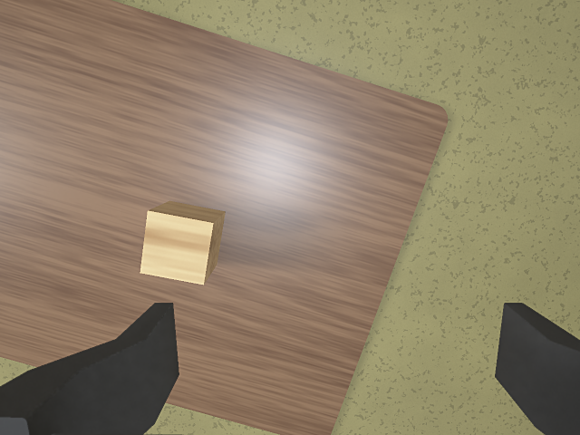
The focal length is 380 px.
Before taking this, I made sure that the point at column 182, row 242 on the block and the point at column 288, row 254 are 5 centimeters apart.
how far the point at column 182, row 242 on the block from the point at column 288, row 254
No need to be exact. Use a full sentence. The distance from the point at column 182, row 242 on the block to the point at column 288, row 254 is 5 centimeters.
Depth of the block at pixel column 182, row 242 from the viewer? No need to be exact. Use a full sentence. The distance between the lens and the block at pixel column 182, row 242 is 15 centimeters.
